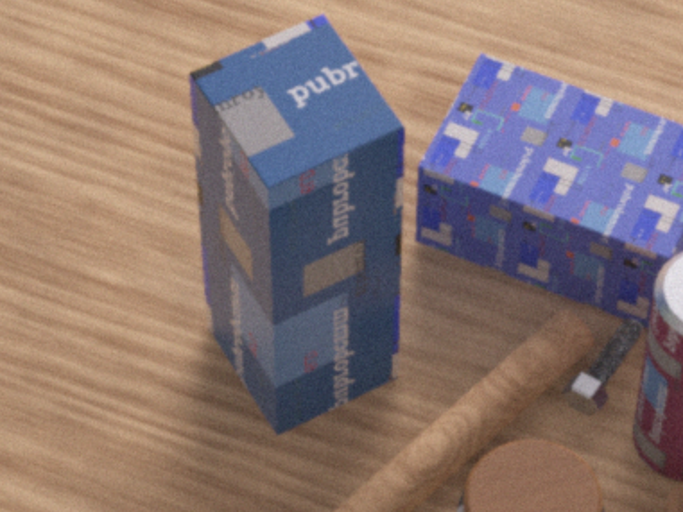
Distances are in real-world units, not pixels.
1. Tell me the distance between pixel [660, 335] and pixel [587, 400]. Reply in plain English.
The direct distance between pixel [660, 335] and pixel [587, 400] works out to 11 cm.
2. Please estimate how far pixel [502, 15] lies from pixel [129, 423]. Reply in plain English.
The vector from pixel [502, 15] to pixel [129, 423] has a length of 32 cm.
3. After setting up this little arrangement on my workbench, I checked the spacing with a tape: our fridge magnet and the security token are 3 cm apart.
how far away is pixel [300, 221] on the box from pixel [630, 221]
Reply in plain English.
Measured in 3D, the distance from pixel [300, 221] on the box to pixel [630, 221] is 21 cm.
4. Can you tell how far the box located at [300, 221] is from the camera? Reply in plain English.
The box located at [300, 221] sits 133 cm from the camera.
